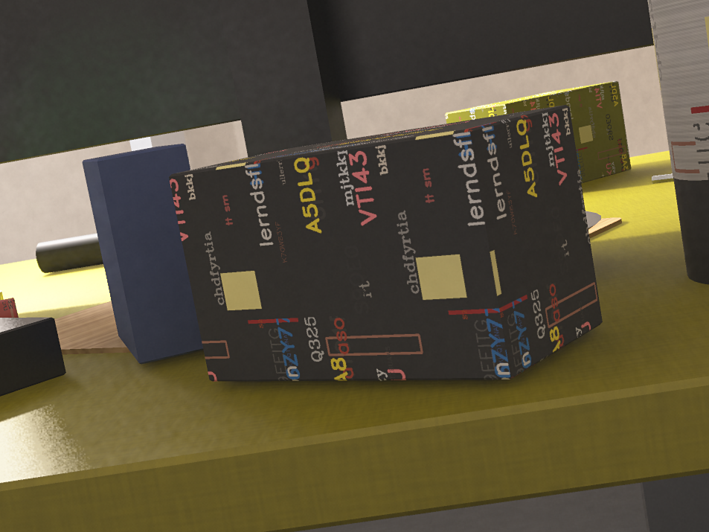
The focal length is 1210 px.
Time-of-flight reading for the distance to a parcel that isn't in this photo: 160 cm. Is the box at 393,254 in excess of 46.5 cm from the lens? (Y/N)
N
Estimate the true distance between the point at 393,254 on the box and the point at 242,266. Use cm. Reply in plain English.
Going straight from the point at 393,254 on the box to the point at 242,266 covers 6.2 cm.
